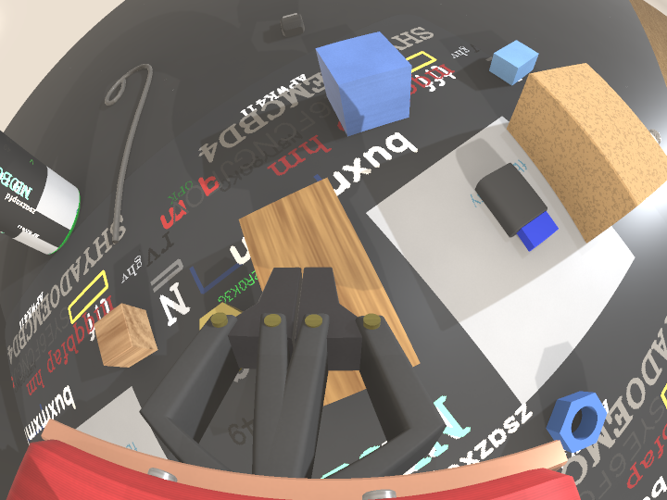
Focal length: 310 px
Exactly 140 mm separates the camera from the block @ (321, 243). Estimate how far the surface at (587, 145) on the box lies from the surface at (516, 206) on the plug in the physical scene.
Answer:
approximately 55 mm
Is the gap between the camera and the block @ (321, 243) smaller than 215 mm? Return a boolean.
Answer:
true
